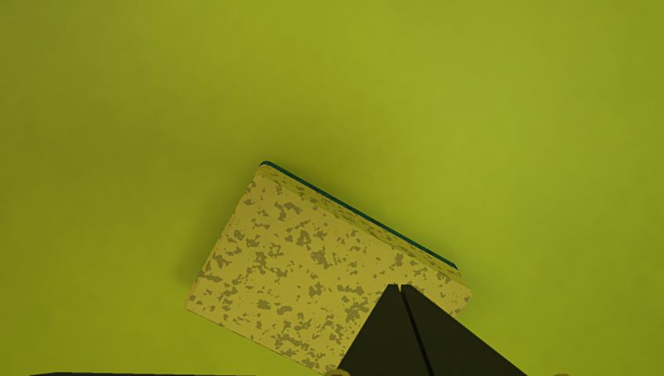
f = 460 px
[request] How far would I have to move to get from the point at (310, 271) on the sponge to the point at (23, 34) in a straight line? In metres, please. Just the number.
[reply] 0.159
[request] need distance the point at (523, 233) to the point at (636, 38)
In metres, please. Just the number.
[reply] 0.1
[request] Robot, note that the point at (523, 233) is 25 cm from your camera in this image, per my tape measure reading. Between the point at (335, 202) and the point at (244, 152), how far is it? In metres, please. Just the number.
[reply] 0.053
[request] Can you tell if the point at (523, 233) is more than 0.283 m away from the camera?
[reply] no
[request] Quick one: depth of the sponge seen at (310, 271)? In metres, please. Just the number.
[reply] 0.219
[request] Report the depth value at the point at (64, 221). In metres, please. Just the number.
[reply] 0.244
